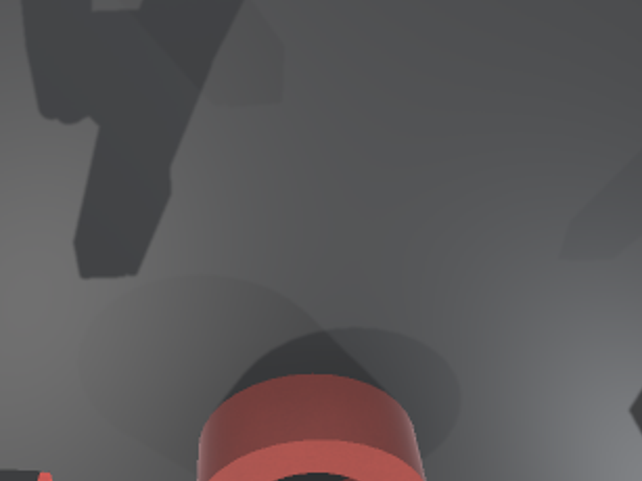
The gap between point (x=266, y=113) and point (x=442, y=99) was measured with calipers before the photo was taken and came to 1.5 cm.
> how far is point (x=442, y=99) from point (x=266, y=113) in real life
The answer is 1.5 cm.
